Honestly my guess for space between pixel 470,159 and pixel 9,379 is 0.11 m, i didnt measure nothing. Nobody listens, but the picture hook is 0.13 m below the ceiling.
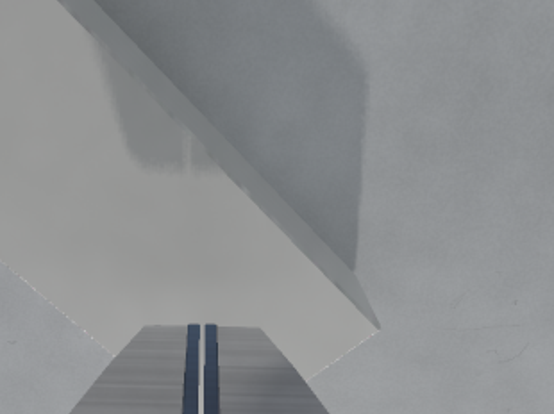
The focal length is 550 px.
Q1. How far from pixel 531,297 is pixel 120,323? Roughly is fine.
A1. 0.11 m

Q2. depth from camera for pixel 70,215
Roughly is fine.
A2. 0.11 m

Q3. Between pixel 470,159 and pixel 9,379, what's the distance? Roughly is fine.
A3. 0.14 m

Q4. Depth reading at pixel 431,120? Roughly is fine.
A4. 0.13 m

